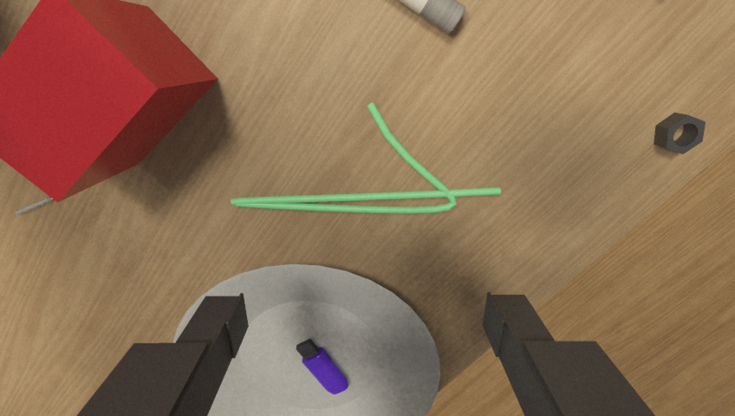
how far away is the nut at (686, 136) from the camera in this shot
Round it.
Roughly 8 inches from the viewpoint.
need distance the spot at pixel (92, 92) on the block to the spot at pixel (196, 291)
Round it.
About 6 inches apart.
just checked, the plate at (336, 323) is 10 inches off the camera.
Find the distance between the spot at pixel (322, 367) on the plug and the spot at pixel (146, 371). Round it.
Straight line: 7 inches.
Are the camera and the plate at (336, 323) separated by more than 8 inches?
yes
